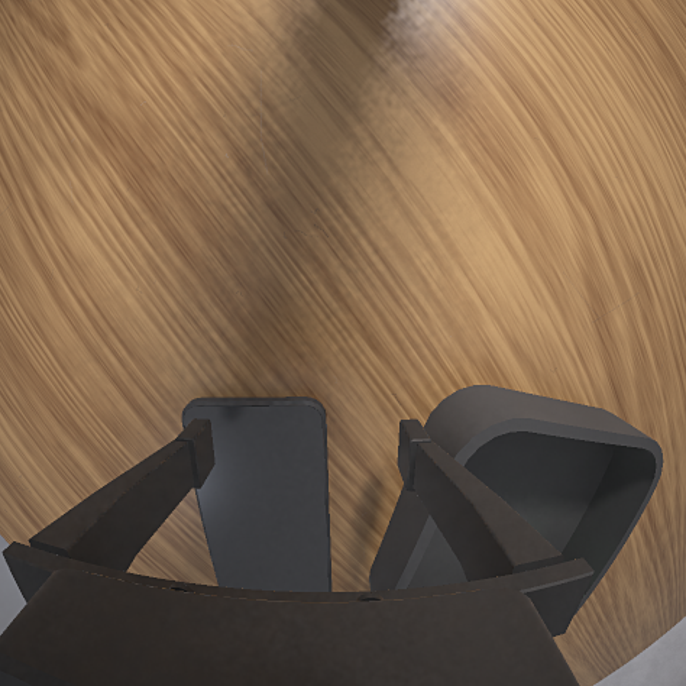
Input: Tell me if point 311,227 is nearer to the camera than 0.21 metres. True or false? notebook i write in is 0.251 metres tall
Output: True
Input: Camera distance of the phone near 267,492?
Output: Approx. 0.185 metres
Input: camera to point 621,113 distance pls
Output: Approx. 0.156 metres
